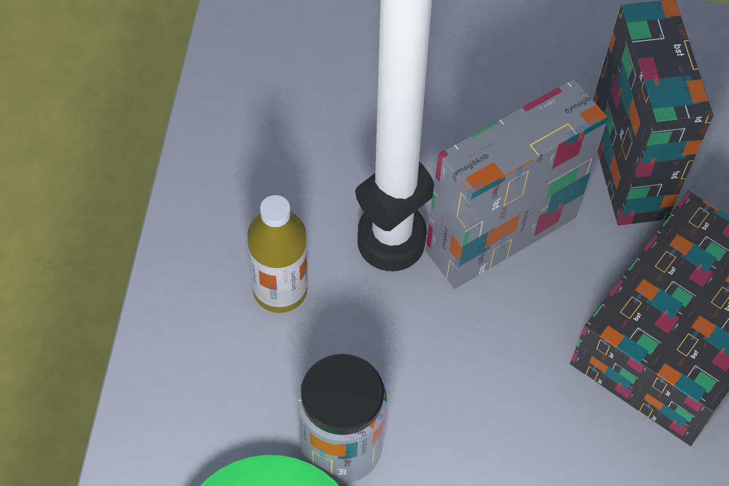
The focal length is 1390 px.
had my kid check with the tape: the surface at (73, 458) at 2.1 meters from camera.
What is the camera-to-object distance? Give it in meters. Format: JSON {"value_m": 2.1}
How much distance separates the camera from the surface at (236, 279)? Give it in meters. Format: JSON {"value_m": 1.53}
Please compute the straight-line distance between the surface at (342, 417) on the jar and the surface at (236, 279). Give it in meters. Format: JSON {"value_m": 0.29}
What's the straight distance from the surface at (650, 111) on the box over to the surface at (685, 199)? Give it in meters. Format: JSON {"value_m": 0.13}
